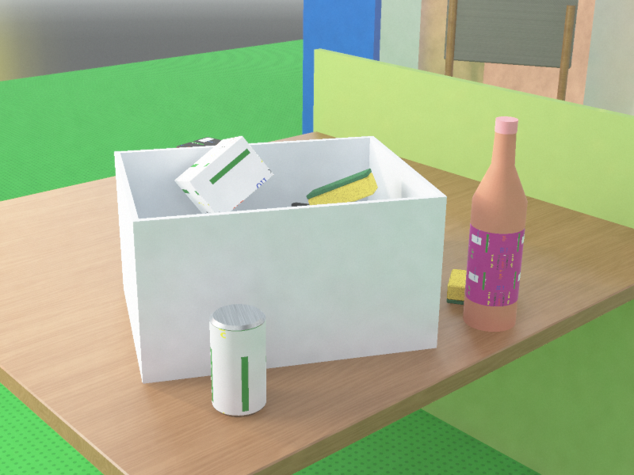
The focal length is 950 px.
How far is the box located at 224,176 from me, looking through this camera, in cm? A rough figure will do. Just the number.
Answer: 126
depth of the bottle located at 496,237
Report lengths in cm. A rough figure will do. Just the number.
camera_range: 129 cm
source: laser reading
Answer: 129
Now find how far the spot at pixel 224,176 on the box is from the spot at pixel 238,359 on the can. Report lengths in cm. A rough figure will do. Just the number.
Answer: 28
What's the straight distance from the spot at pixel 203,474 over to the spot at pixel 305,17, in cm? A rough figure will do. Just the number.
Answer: 293
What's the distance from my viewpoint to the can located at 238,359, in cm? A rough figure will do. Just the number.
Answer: 109
